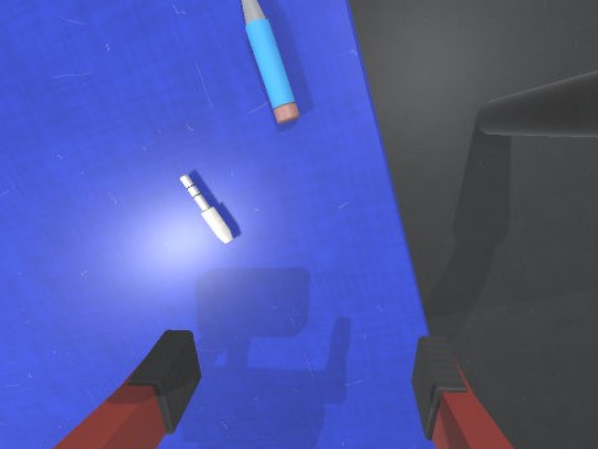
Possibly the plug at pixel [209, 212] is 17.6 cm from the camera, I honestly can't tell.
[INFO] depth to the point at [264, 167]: 23.3 cm
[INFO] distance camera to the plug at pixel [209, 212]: 24.4 cm
